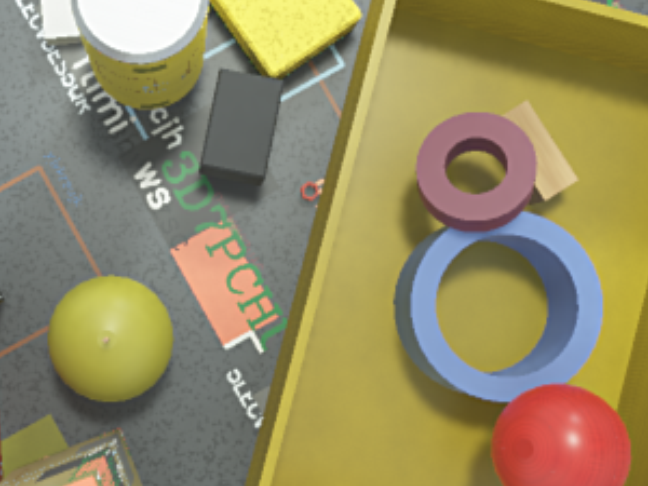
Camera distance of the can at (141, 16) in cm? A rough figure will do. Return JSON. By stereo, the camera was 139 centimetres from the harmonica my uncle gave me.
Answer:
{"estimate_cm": 50}
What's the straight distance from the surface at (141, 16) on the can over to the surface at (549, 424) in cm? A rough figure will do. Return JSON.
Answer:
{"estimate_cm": 28}
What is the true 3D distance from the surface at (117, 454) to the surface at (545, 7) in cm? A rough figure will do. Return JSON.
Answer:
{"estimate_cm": 32}
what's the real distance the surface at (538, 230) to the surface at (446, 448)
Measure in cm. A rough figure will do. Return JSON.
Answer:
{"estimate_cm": 14}
